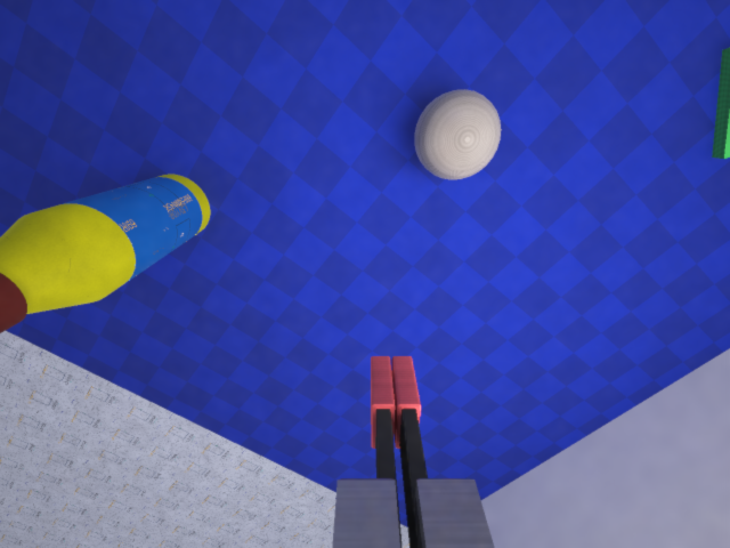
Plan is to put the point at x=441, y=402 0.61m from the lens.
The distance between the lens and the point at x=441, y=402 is 0.37m.
